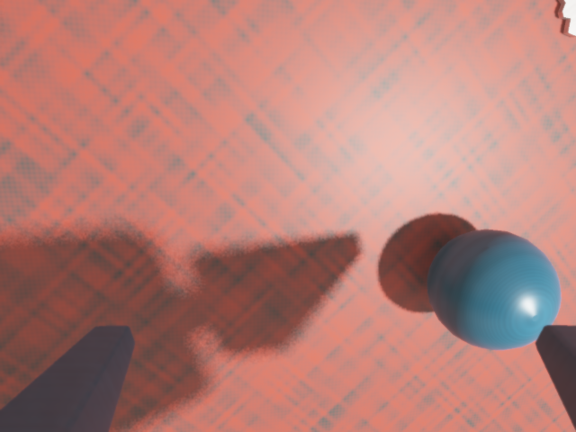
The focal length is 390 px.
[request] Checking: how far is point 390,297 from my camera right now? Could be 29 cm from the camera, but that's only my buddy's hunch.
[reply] The camera is 15 cm from point 390,297.
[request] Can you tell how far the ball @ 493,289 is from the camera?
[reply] The camera is 11.5 cm from the ball @ 493,289.
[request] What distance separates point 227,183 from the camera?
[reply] Its depth is about 12.8 cm.
